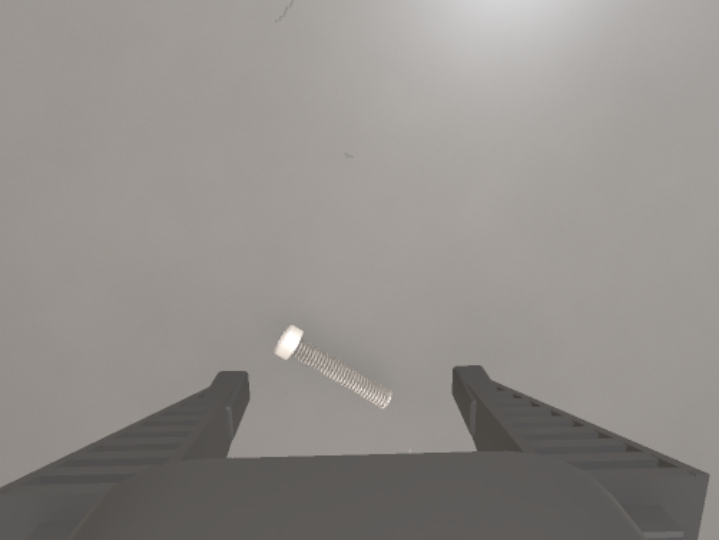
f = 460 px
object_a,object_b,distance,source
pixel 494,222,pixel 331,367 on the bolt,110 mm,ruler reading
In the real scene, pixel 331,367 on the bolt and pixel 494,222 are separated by 110 mm, point to point.
